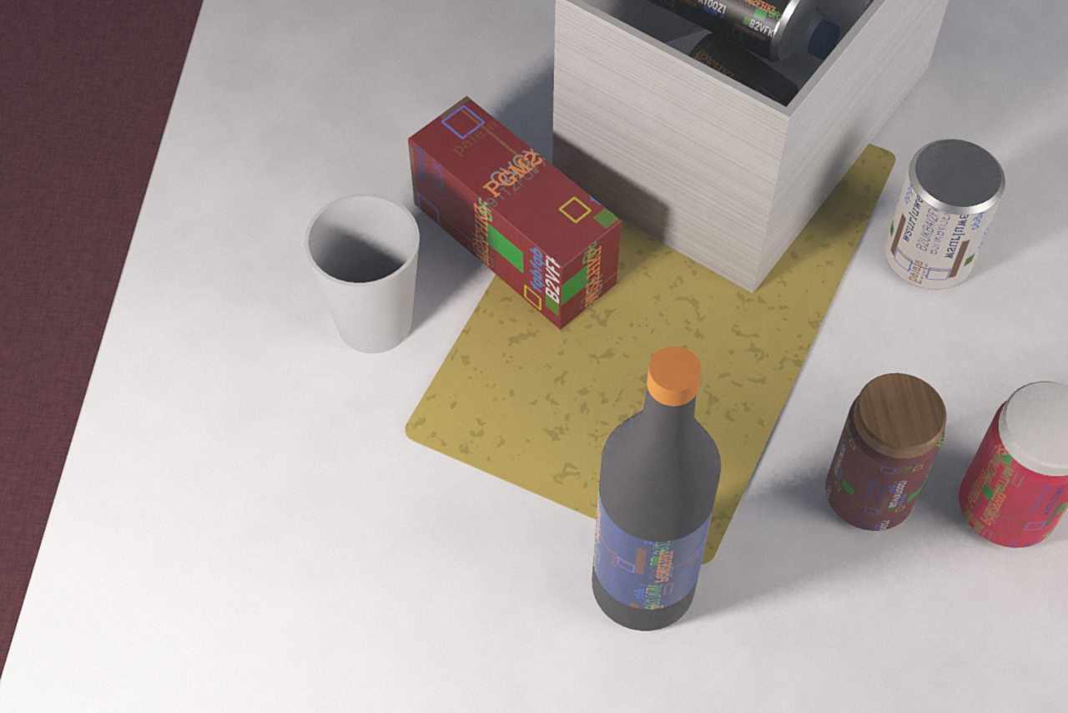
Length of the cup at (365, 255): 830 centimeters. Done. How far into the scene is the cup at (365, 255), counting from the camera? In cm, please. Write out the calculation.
830 centimeters can't be right, so I'll go by the picture.
Actual size ≈ 12.6 cm
Opposite edges: (344, 196), (403, 340)
Size in the image = √((403 − 344)² + (340 − 196)²) = 156 px
Focal length ≈ 1610 px
Depth = focal length × actual size / size in the image = 1610 × 12.6 / 156 = 130.0 cm
